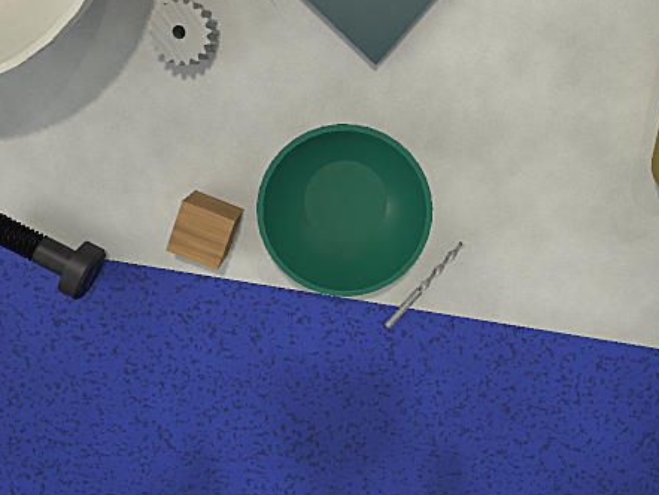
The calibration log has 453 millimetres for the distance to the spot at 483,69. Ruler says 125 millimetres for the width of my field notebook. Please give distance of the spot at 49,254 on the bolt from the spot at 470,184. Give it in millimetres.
299 millimetres
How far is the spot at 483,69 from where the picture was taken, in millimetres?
453 millimetres
